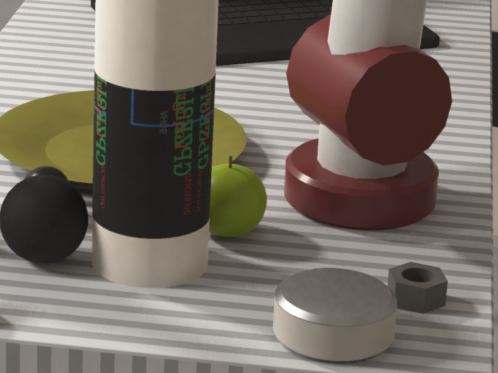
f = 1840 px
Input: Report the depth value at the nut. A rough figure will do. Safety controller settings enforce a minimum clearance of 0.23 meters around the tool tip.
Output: ~1.3 meters
